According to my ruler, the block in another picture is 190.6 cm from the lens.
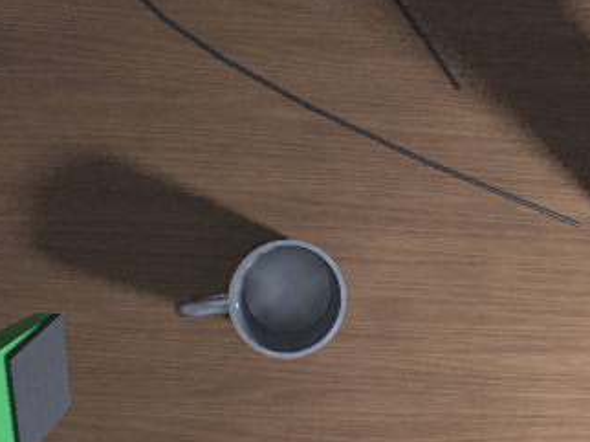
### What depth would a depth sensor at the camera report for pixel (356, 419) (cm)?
44.7 cm

